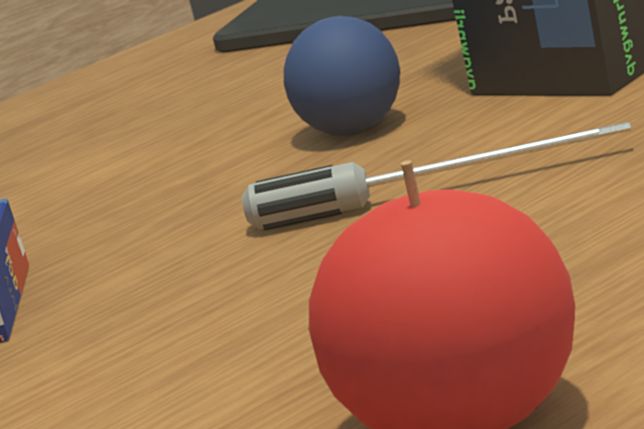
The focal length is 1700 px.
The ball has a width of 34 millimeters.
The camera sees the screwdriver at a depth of 441 millimeters.
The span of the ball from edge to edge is 34 millimeters.
